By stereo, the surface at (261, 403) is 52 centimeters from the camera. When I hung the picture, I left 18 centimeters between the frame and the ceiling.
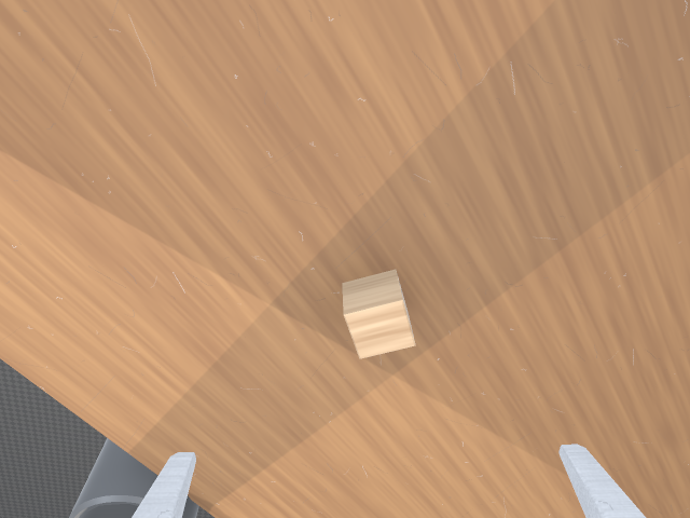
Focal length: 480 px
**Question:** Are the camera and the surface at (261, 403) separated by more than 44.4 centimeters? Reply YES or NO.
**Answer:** YES

